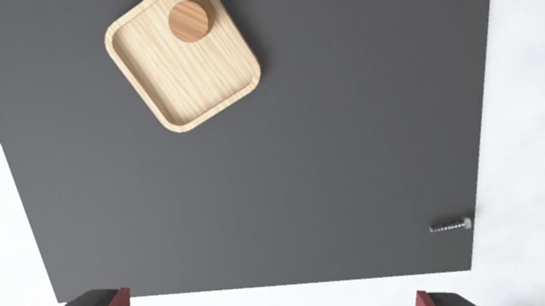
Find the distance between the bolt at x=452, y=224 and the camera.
39.2 cm
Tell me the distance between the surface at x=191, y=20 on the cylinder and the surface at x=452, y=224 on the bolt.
28.6 cm
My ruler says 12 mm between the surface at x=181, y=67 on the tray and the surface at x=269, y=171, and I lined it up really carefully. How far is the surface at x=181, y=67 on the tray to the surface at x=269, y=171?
That 12 mm doesn't fit this picture. I'd estimate 11.7 cm.
